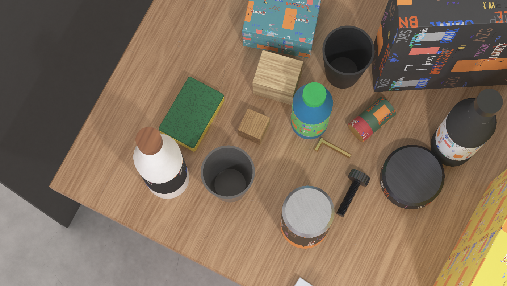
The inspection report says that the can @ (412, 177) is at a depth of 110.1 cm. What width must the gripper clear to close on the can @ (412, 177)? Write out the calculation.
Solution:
Distance from the camera ≈ 110.1 cm (from the question)
Edges: (389, 154), (434, 199)
Apparent span = √((434 - 389)² + (199 - 154)²) = 64 px
Focal length ≈ 950 px
Real span = distance from the camera × apparent span / focal length = 110.1 × 64 / 950 = 7.4 cm
